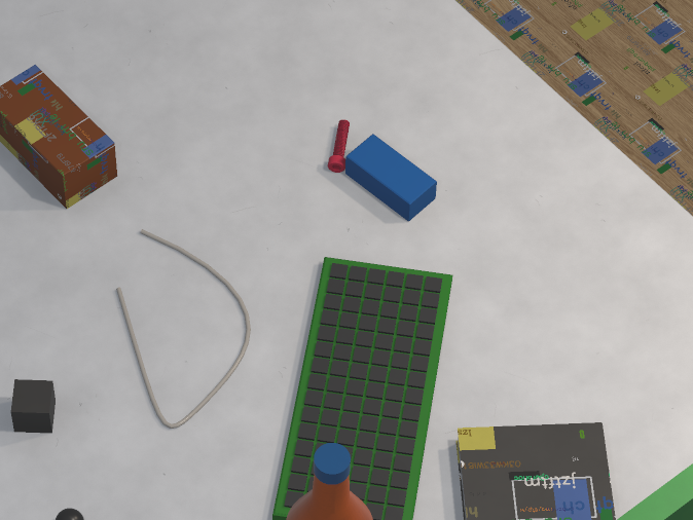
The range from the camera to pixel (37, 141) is 8 ft.
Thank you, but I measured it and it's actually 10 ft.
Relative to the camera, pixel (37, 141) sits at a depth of 10 ft.
